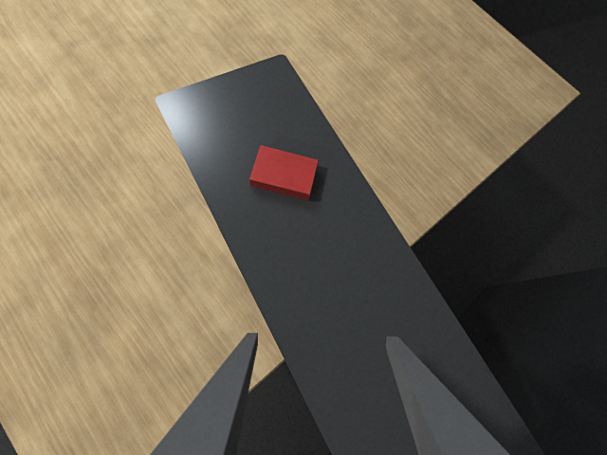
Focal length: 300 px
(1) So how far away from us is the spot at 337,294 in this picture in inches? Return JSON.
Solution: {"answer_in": 14.3}
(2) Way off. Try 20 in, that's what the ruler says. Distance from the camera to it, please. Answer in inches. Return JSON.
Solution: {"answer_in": 20}
